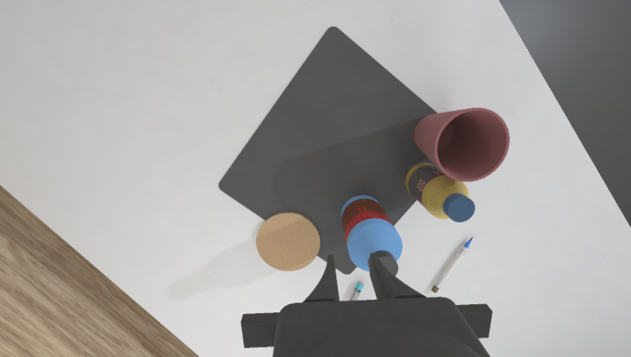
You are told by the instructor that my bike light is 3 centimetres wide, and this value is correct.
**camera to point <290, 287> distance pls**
49 centimetres

